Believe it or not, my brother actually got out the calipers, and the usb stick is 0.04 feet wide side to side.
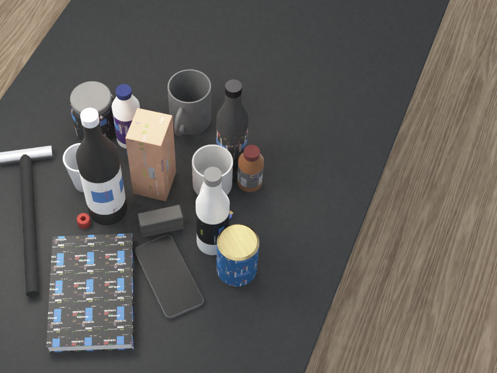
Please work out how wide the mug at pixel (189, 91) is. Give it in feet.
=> 0.3 feet
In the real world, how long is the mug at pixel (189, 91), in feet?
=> 0.4 feet
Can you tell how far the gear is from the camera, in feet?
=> 5.3 feet
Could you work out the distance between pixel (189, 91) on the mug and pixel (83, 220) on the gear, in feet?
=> 1.2 feet
